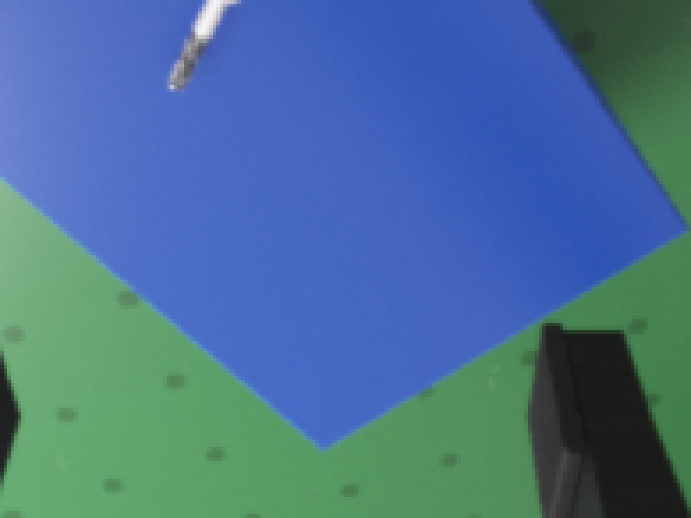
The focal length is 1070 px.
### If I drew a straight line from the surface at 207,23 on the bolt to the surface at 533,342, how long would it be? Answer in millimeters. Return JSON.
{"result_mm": 204}

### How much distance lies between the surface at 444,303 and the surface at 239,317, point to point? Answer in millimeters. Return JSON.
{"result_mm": 48}

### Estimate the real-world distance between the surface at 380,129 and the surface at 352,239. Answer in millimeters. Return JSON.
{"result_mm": 29}

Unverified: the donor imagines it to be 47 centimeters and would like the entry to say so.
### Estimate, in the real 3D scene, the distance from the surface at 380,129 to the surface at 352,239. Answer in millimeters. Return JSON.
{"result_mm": 29}

